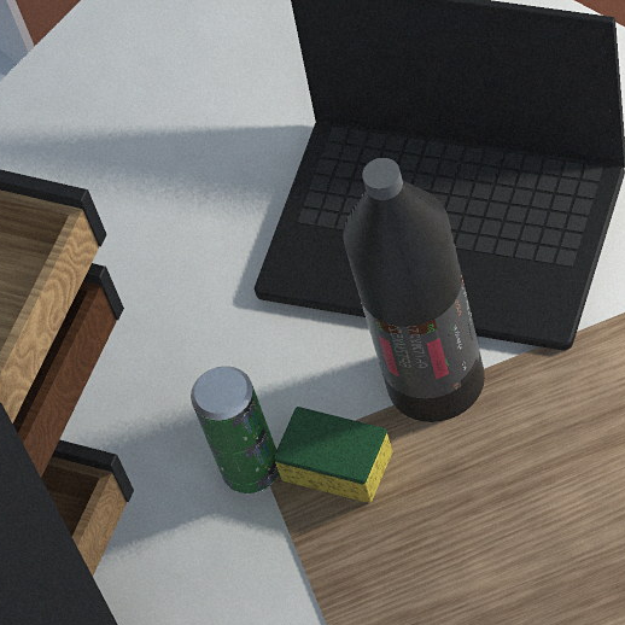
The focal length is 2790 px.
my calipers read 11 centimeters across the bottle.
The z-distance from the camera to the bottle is 293 centimeters.
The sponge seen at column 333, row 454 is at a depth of 308 centimeters.
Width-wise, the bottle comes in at 11 centimeters.
